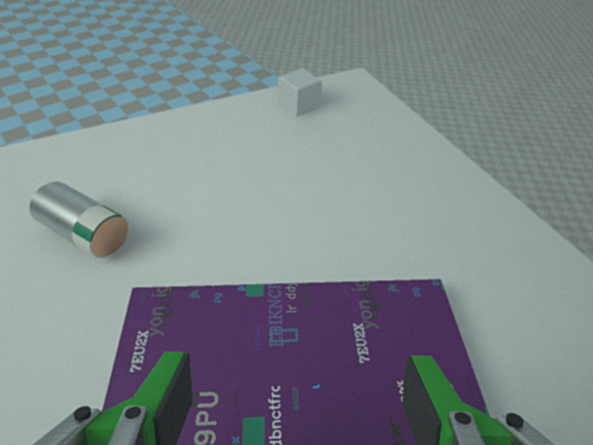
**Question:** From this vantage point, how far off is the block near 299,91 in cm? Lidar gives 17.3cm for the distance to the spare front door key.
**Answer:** That's 38.7 cm.

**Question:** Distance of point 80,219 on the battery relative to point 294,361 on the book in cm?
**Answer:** Roughly 16.6 cm in a straight line.

